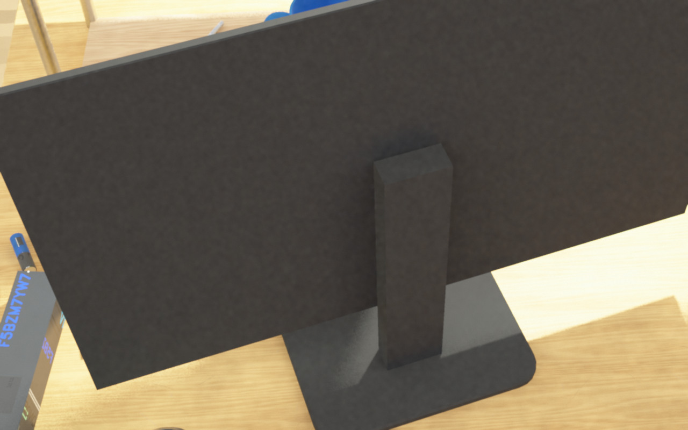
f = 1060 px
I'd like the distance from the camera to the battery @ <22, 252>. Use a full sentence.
The camera sees the battery @ <22, 252> at a depth of 1104mm.

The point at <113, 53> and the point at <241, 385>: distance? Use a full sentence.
Measured in 3D, the distance from the point at <113, 53> to the point at <241, 385> is 493mm.

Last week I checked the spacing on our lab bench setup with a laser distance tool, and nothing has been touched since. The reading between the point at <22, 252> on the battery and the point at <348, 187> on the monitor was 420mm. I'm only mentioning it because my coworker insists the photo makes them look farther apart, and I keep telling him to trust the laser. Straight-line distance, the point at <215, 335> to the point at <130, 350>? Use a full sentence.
Going straight from the point at <215, 335> to the point at <130, 350> covers 70mm.

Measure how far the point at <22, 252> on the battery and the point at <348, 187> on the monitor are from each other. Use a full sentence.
The direct distance between the point at <22, 252> on the battery and the point at <348, 187> on the monitor works out to 420mm.

